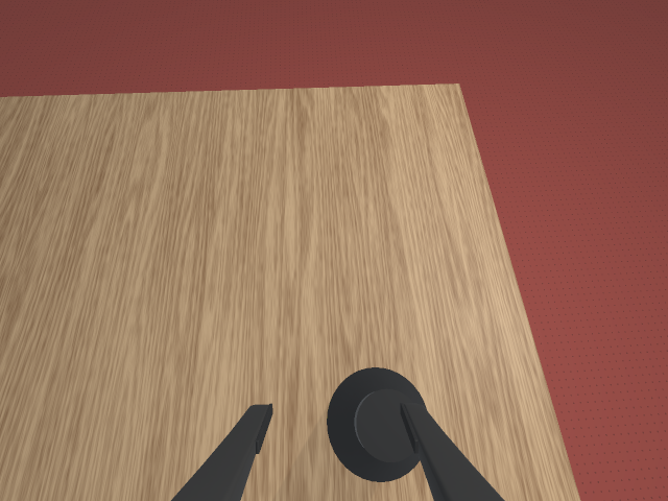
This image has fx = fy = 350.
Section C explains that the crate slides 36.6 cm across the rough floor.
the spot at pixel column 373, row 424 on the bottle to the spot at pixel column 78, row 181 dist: 38 cm.
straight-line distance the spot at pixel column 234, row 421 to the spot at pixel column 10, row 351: 19.9 cm.
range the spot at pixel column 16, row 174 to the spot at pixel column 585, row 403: 152.6 cm.
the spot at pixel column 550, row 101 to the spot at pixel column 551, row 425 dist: 192.2 cm.
